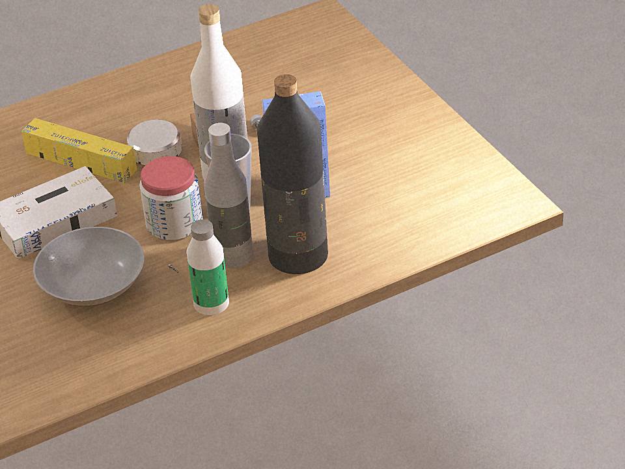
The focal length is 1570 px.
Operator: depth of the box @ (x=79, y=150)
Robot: 2.45 m.
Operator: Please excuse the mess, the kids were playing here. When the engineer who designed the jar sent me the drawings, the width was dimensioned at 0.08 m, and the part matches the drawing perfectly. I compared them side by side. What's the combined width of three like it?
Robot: 0.24 m.
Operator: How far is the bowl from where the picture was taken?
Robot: 2.19 m.
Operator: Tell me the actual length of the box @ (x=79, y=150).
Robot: 0.19 m.
